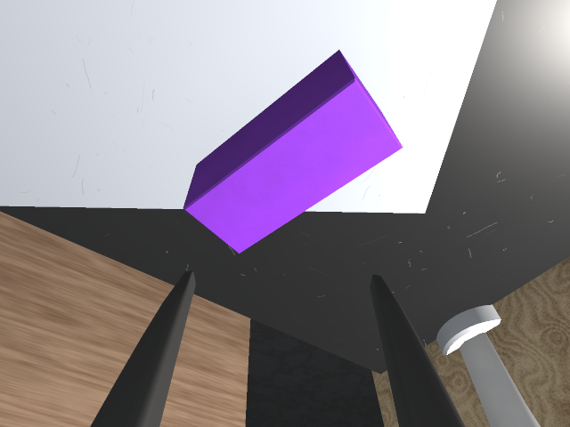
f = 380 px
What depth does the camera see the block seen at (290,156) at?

20.3 centimeters

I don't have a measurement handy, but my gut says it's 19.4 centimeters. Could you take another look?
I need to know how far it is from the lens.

20.3 centimeters

